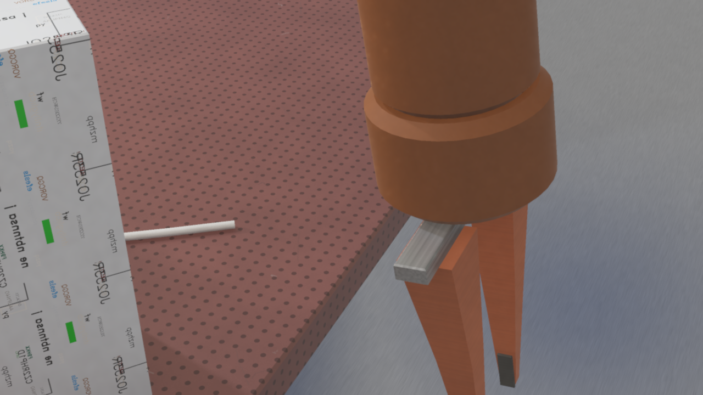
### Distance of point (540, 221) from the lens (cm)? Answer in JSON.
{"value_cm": 192.8}

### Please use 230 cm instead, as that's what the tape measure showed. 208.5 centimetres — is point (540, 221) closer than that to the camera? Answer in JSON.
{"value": false}

